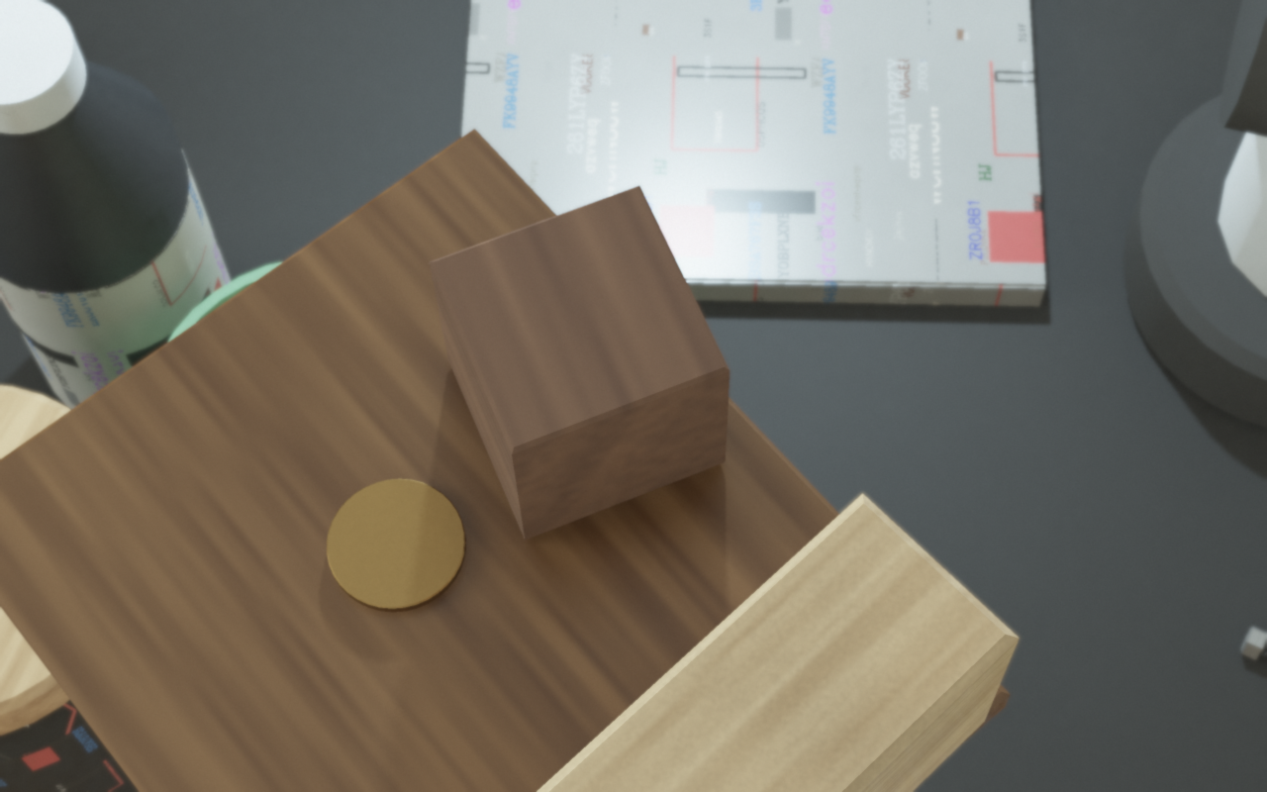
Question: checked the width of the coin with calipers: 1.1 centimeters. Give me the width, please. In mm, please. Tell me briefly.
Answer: 11 millimeters

